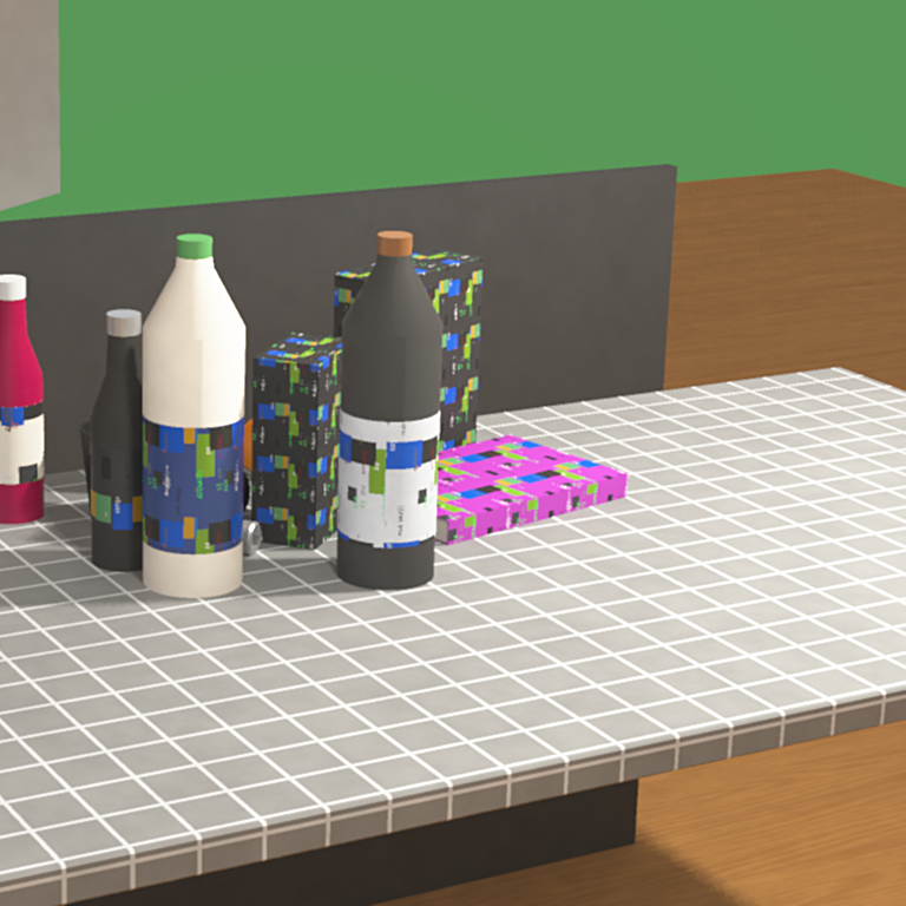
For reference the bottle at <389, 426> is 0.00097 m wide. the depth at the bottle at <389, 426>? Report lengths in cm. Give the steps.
0.00097 m can't be right, so I'll go by the picture.
Actual size ≈ 8.6 cm
Edge pixels: (340, 409), (439, 412)
Size in pixels = √((439 − 340)² + (412 − 409)²) = 99 px
Focal length ≈ 2510 px
Depth = focal length × actual size / size in pixels = 2510 × 8.6 / 99 = 218.0 cm
